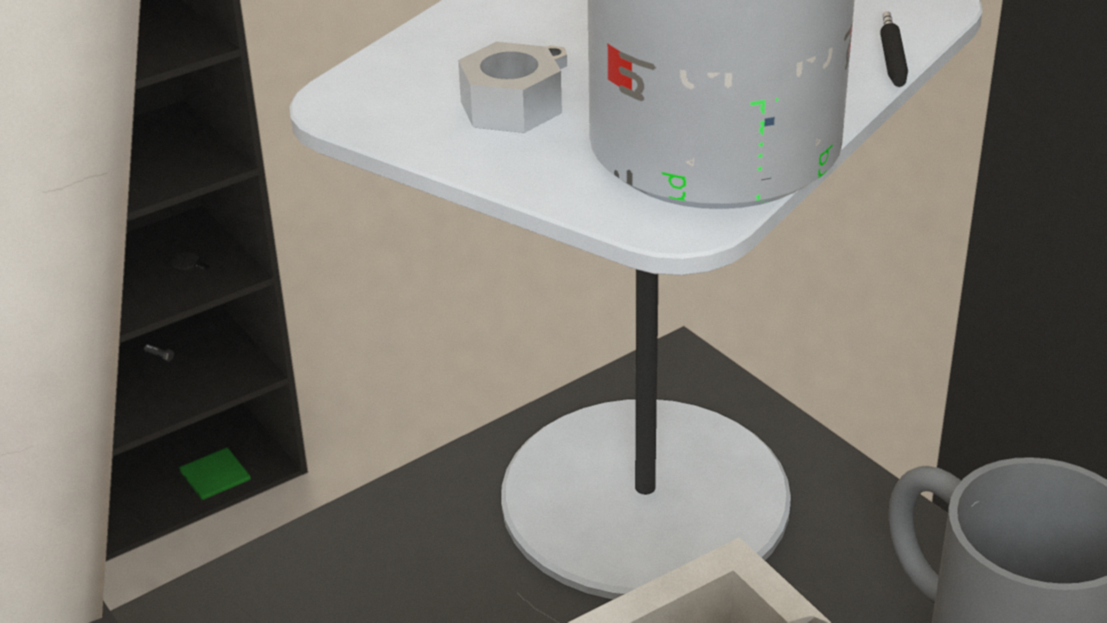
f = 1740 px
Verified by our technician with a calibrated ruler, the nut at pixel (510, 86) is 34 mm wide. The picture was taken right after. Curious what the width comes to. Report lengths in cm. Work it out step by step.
Real size ≈ 3.4 cm (from the question)
There's nothing to calculate: the width is 3.4 cm.
